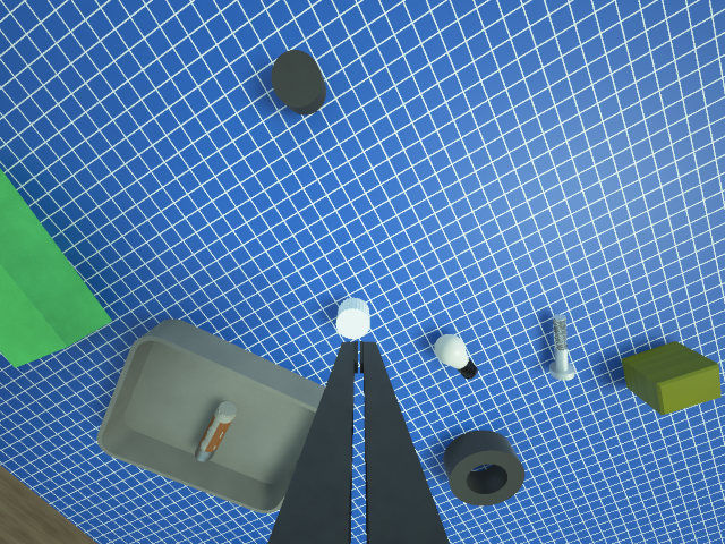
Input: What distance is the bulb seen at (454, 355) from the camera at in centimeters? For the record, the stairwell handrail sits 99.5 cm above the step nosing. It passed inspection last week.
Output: 19.7 cm
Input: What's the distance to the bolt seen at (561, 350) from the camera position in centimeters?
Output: 20.7 cm
